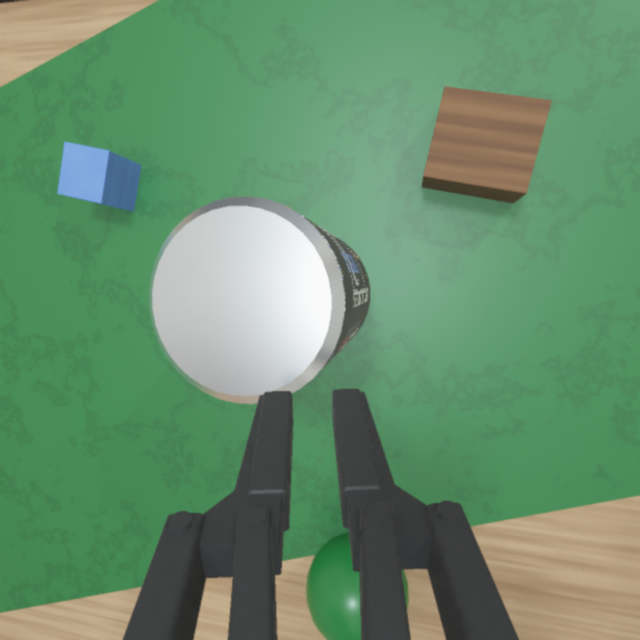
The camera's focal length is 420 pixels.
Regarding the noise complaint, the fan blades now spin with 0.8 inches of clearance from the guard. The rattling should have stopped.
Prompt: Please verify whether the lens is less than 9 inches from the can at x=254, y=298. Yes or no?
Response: yes

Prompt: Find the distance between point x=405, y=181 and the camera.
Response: 9 inches

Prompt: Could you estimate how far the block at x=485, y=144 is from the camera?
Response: 8 inches

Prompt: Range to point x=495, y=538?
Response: 10 inches

